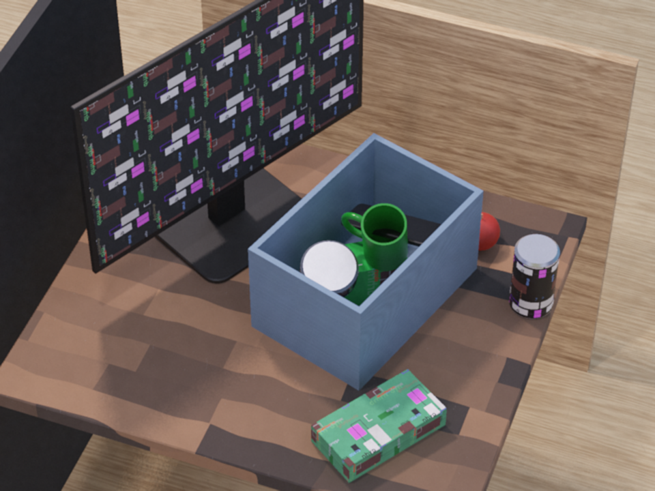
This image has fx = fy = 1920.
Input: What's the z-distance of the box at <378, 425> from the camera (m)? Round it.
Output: Around 2.7m.
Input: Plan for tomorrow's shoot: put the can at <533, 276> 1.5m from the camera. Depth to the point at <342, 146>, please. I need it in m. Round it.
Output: Around 3.4m.
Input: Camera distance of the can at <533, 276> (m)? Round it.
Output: Around 2.8m.
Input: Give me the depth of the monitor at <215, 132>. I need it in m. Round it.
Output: Around 2.8m.
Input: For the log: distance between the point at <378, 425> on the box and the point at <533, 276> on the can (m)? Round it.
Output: Around 0.3m.
